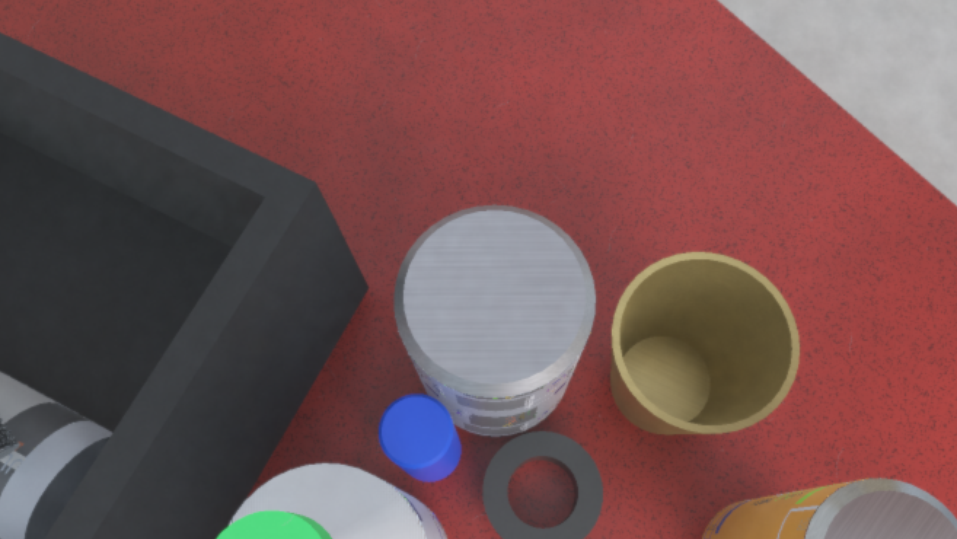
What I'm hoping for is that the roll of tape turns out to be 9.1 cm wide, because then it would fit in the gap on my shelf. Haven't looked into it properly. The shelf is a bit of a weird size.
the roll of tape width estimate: 5.3 cm.
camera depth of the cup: 37.6 cm.
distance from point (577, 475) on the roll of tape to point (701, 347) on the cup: 8.9 cm.
